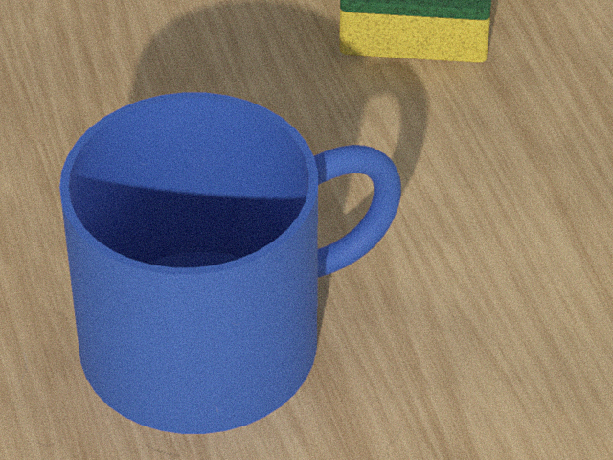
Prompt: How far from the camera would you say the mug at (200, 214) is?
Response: I'd estimate 0.776 m.

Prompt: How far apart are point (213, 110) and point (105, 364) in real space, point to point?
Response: ~0.096 m

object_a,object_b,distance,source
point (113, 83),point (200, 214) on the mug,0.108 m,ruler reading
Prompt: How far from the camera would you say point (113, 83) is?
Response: 0.86 m.

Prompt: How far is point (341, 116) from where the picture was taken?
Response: It's 0.847 m away.

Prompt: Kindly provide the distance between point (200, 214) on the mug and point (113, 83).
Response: I get 0.108 m.

